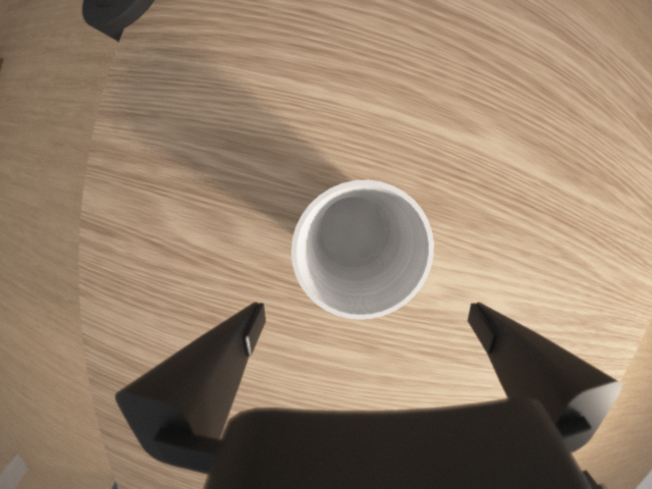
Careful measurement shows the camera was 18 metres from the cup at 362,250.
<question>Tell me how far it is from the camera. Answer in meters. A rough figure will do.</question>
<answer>I think there's been a mix-up: it looks like 0.25 metres, not 18 metres.</answer>
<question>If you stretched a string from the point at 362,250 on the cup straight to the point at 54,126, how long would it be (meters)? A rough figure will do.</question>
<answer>Just about 1.29 metres.</answer>
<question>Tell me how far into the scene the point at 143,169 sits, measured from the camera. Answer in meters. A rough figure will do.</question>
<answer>Looks like 0.24 metres.</answer>
